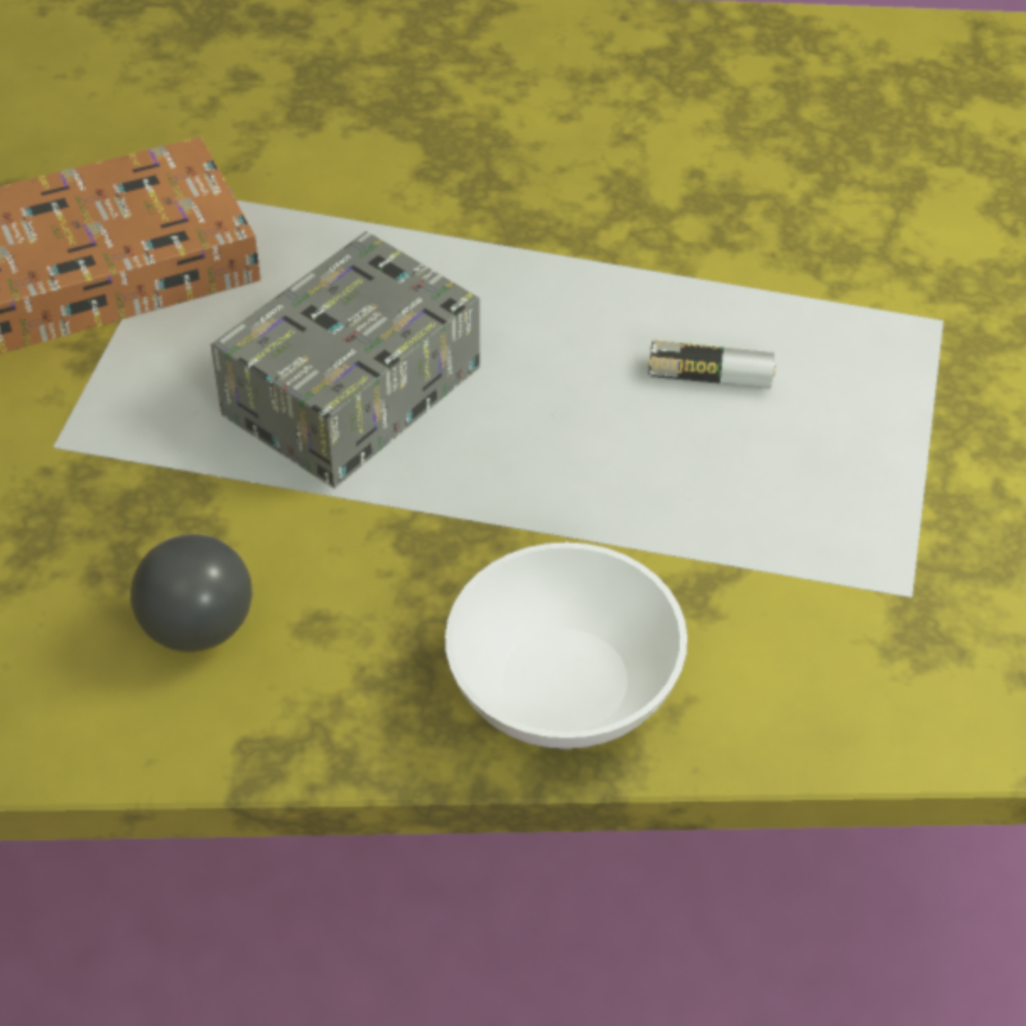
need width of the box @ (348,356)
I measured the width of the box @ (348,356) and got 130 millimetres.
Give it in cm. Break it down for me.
Real size = 13.0 cm, as given
So the width is 13.0 cm.
